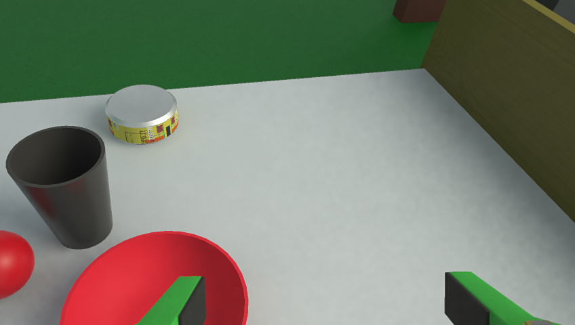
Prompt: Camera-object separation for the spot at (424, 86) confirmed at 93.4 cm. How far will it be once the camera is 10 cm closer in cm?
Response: 83.4 cm

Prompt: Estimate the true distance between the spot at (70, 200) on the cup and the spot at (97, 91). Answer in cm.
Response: about 217.9 cm

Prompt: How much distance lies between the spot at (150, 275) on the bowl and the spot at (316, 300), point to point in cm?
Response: about 21.4 cm

